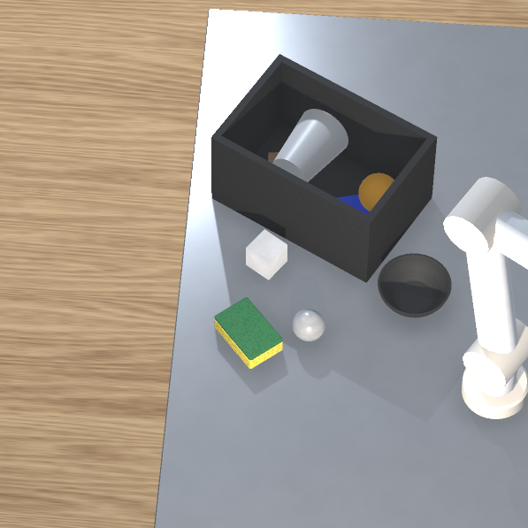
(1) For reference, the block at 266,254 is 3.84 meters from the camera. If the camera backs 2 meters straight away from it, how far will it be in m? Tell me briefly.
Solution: Going by the figure you gave, it's 5.84 meters.
